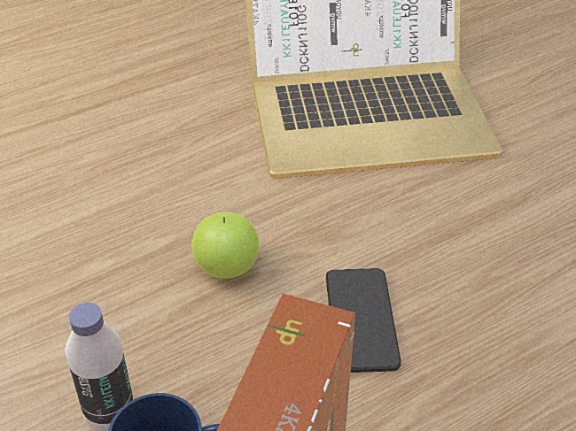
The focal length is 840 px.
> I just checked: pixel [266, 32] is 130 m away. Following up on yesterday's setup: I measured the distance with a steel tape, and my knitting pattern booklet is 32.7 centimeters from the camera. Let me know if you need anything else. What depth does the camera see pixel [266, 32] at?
About 128.1 centimeters, going by the photo. Is 130 m a typo?
